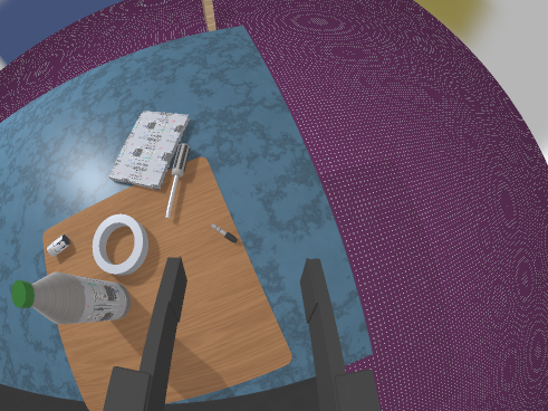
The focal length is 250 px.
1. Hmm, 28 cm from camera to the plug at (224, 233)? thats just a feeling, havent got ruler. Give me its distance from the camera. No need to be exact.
39 cm
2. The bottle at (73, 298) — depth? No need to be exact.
20 cm
